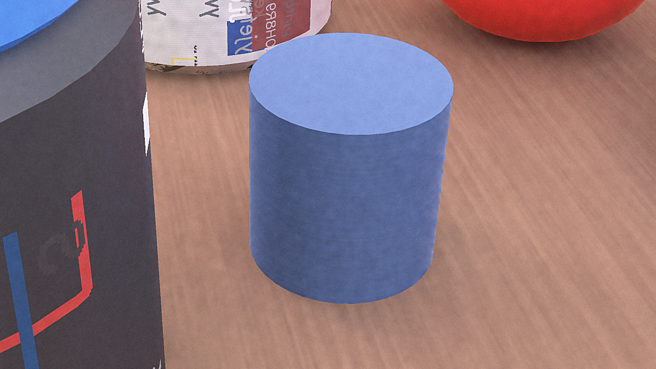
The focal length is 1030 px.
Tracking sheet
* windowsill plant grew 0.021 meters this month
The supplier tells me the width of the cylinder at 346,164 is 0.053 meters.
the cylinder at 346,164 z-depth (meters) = 0.262
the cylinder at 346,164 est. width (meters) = 0.053
